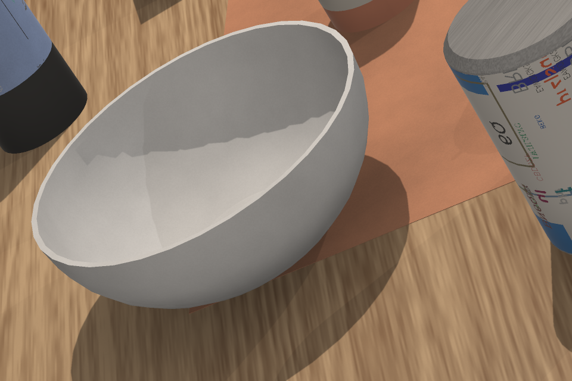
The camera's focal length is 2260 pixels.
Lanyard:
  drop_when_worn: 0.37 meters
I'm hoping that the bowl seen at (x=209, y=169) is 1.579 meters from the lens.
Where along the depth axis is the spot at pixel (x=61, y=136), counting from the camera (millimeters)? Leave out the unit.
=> 1308
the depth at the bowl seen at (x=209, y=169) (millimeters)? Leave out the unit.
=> 1155
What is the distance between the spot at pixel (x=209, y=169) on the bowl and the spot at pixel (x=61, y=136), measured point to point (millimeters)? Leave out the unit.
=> 180
